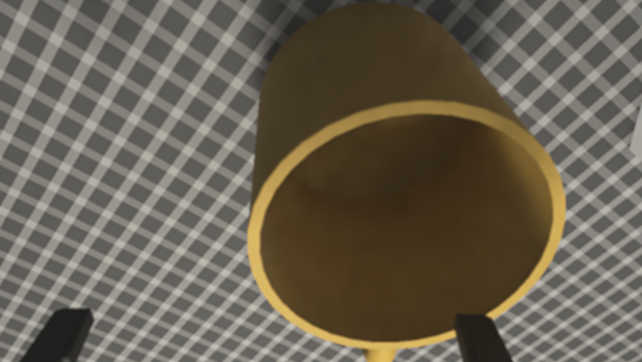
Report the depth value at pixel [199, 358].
27.4 centimeters
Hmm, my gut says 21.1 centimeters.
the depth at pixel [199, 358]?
27.4 centimeters
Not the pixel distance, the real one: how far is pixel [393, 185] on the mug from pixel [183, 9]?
10.3 centimeters
